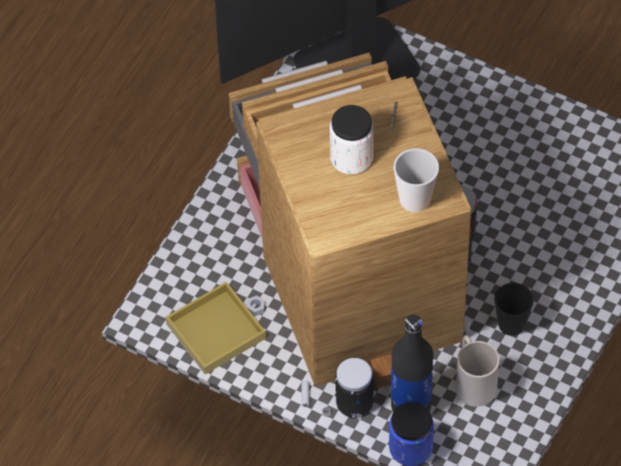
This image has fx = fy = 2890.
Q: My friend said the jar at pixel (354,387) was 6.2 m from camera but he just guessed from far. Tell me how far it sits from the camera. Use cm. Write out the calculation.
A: True size ≈ 6.9 cm
Edge pixels: (335, 387), (372, 387)
Apparent size = 372 − 335 = 37 px
Distance from the camera = focal length × true size / apparent size = 2890 × 6.9 / 37 = 538.9 cm
